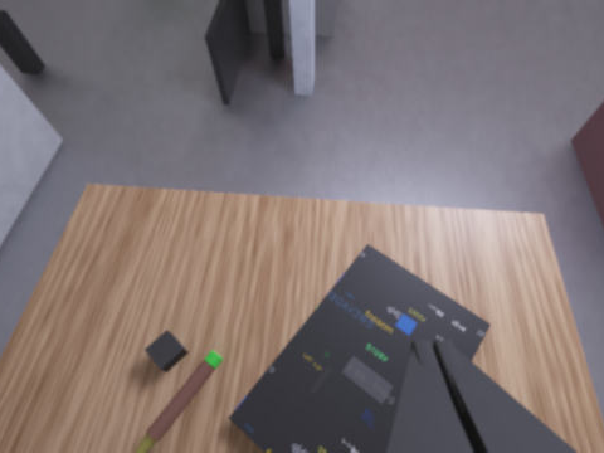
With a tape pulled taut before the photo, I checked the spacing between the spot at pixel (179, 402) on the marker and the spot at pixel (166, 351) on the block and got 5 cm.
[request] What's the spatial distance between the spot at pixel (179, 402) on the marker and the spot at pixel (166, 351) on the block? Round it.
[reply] 5 cm.
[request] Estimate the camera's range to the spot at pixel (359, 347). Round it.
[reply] Approximately 37 cm.
